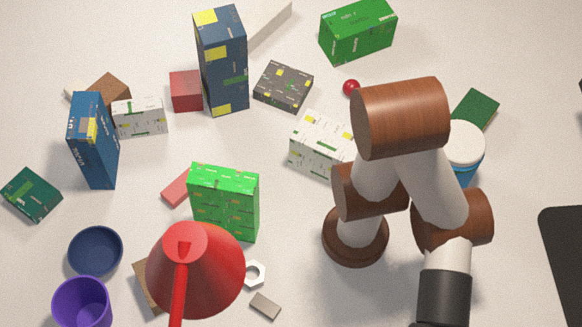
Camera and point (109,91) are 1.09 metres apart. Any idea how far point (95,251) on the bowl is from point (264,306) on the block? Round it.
0.28 metres.
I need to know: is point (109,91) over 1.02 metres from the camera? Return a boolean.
True
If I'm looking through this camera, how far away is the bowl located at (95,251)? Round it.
1.02 metres.
